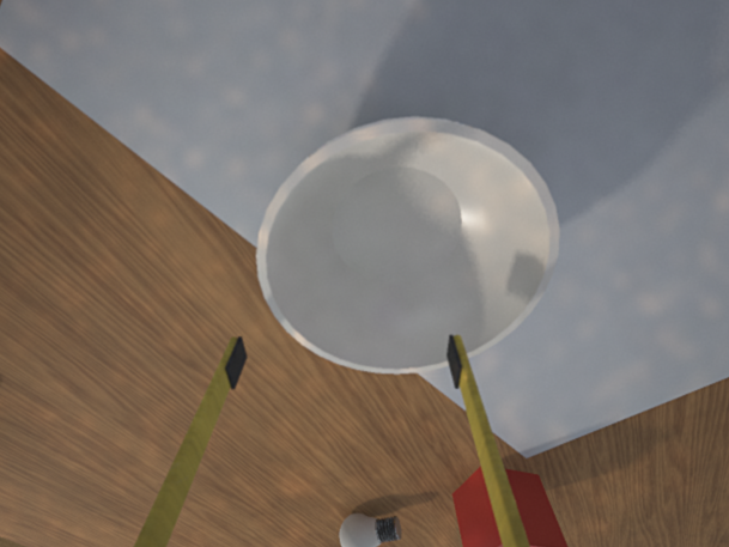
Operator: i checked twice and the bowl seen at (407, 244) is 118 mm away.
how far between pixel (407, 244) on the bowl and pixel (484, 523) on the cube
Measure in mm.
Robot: 167 mm
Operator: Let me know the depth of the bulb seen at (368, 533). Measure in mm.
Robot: 221 mm
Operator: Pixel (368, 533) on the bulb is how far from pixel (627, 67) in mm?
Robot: 256 mm
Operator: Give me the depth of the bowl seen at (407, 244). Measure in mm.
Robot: 118 mm
